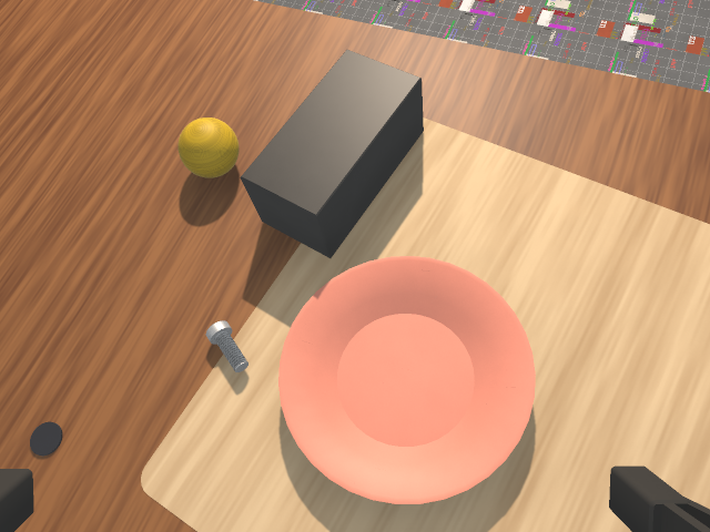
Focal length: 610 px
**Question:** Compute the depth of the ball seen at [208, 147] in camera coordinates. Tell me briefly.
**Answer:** The z-distance from the camera to the ball seen at [208, 147] is 41.6 cm.

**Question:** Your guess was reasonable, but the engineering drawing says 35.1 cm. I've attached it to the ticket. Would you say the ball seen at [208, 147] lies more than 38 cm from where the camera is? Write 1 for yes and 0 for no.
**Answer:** 0

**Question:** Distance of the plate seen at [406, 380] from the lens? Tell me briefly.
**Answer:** The plate seen at [406, 380] has a depth from the camera of 30.3 cm.

